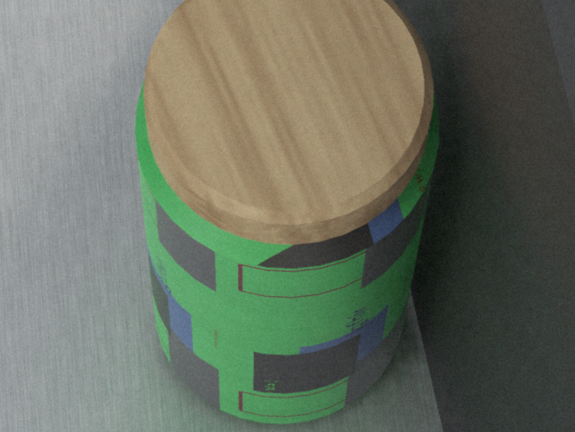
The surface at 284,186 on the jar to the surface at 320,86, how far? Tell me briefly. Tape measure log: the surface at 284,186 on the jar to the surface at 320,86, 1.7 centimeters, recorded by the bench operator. I get 1.7 centimeters.
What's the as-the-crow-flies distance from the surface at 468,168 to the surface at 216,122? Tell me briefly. Straight line: 4 centimeters.
